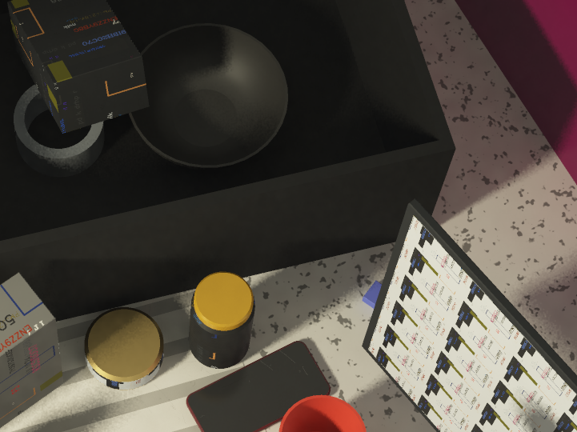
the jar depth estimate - 1.88 m
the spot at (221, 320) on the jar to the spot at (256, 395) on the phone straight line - 0.14 m
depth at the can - 1.97 m
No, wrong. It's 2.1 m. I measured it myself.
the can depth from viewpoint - 2.1 m
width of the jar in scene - 0.07 m
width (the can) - 0.09 m
